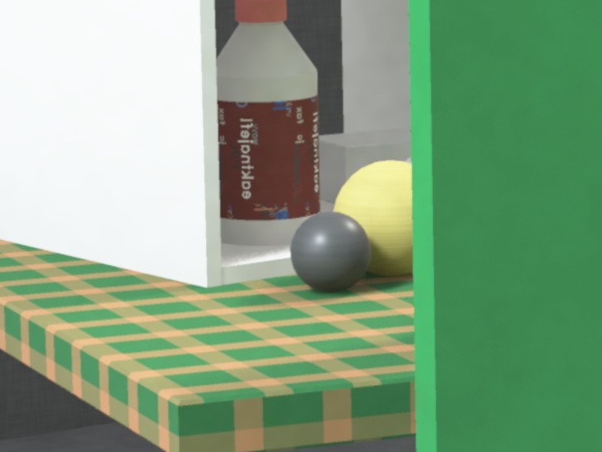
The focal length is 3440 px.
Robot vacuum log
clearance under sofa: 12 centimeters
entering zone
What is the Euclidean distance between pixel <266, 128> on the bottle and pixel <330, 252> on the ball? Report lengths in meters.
0.14

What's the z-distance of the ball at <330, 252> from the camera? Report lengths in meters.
1.89

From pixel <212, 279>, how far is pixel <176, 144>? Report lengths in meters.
0.08

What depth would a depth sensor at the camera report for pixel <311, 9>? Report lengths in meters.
4.89

